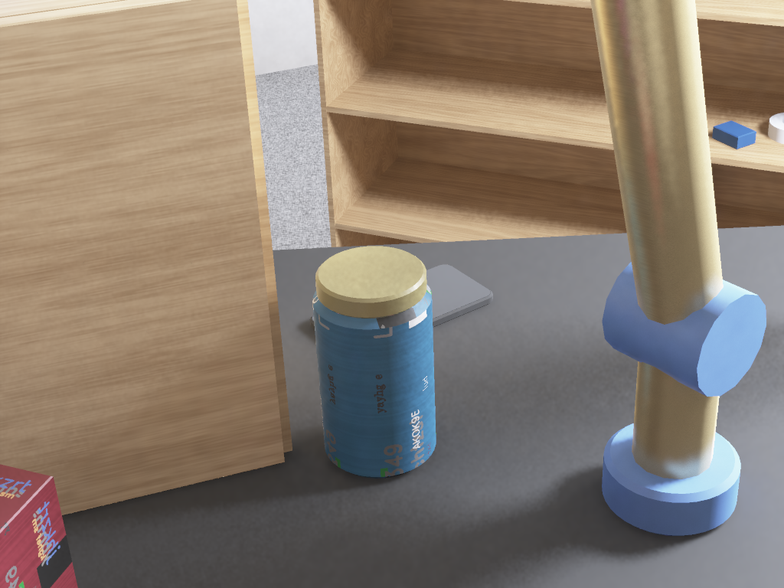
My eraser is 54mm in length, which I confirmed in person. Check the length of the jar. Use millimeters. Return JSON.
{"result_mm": 158}
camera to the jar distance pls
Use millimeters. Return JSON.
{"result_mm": 841}
